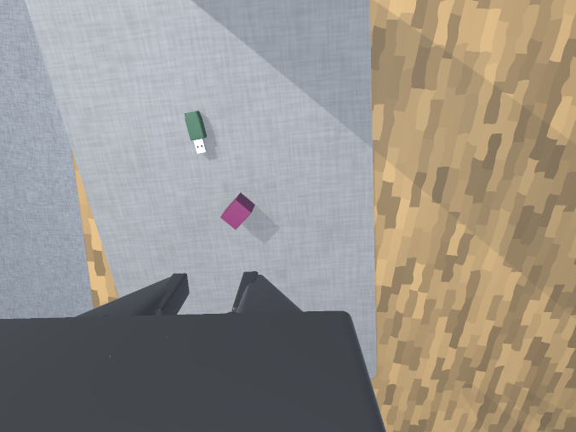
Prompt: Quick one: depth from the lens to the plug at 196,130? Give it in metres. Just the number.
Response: 0.278

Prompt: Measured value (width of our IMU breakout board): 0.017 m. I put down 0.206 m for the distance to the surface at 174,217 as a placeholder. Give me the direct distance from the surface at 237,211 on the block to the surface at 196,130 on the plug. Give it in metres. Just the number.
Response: 0.077

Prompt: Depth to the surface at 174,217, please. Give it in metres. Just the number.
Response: 0.317

